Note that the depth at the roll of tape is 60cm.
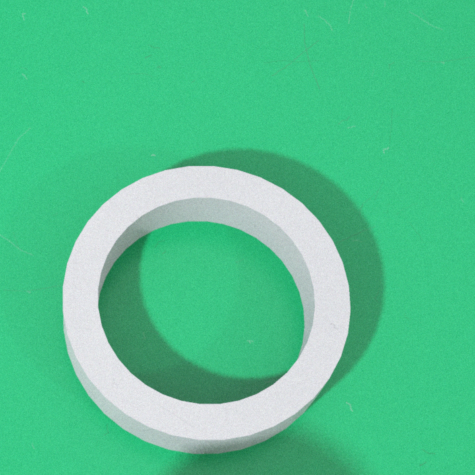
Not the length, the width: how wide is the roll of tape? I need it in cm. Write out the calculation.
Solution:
Distance from the camera ~ 60.0 cm (your figure)
Endpoints: (63, 310), (349, 310)
Span in pixels = 349 - 63 = 286 px
Focal length ~ 1420 px
Physical span = distance from the camera * span in pixels / focal length = 60.0 * 286 / 1420 = 12.1 cm
